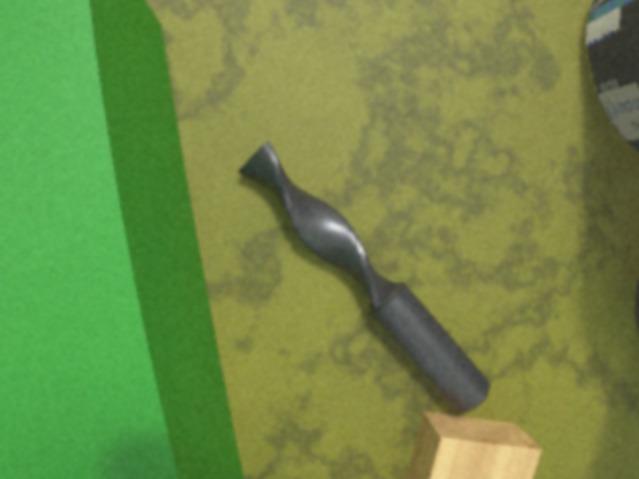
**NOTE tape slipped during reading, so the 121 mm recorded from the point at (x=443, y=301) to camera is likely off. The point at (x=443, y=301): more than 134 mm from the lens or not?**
Yes

